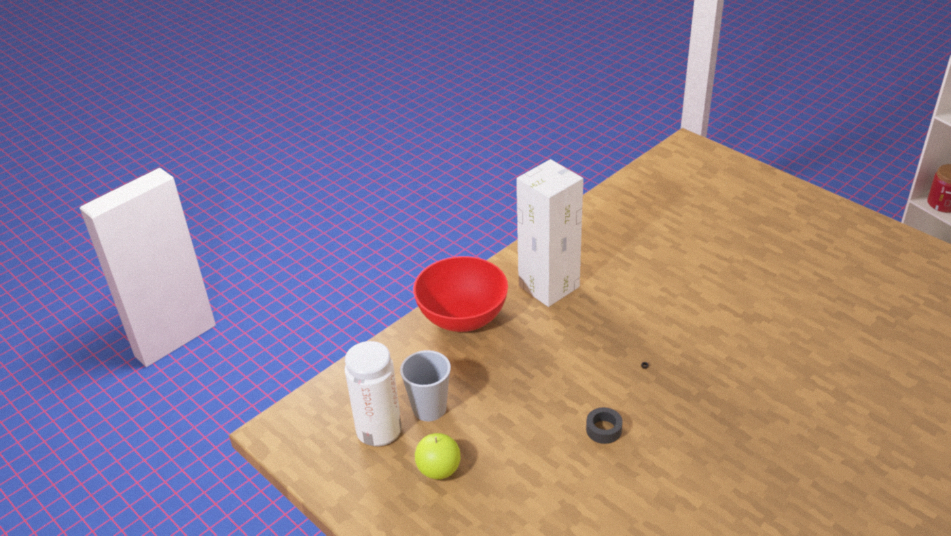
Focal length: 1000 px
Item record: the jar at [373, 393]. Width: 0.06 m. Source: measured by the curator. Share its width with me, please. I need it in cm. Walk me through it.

Real size ~ 6.0 cm (from the question)
So the width is 6.0 cm.
